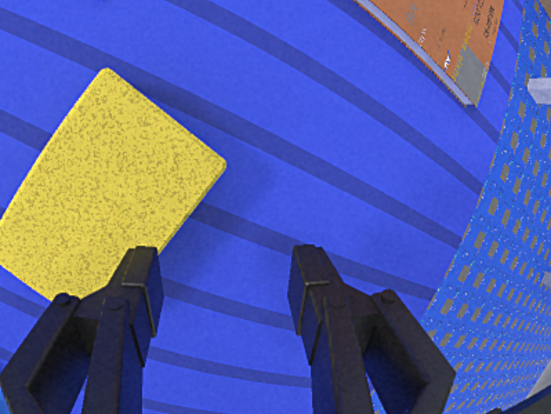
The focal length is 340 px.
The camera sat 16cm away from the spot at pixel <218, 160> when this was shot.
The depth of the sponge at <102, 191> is 14.4cm.
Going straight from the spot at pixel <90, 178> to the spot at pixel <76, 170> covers 0.8cm.
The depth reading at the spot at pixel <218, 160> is 16cm.
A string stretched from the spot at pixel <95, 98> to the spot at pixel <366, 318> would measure 14.2cm.
